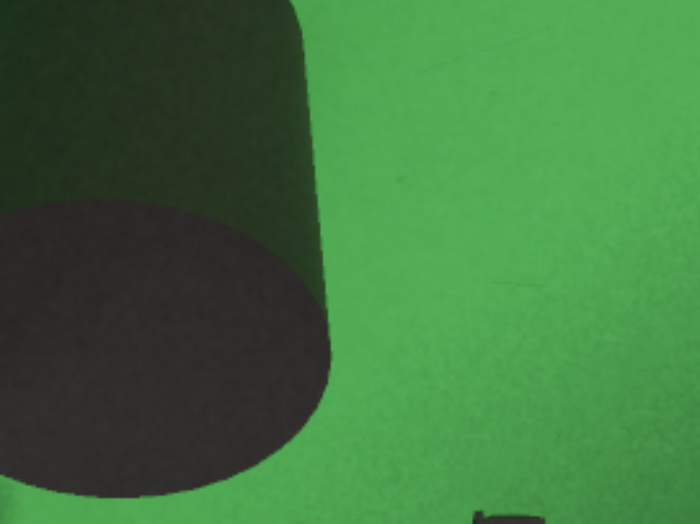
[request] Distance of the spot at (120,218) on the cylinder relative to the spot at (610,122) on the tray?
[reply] 7.4 cm
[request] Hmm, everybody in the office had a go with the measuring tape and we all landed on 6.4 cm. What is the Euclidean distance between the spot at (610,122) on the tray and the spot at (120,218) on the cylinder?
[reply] 6.4 cm
